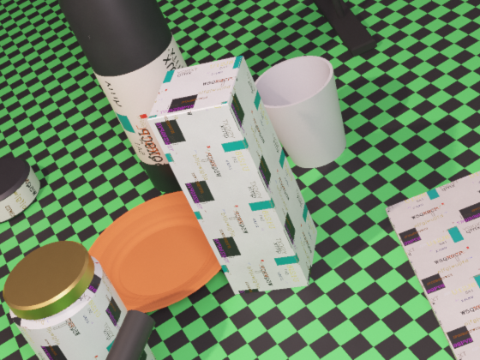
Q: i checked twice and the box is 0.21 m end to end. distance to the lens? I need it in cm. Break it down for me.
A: Actual span: about 21.0 cm (your figure)
Opposite edges: (187, 68), (280, 288)
Apparent span = sqrt((280 - 187)^2 + (288 - 68)^2) = 239 px
Focal length: about 990 px
Depth = focal length * actual span / apparent span = 990 * 21.0 / 239 = 87.0 cm
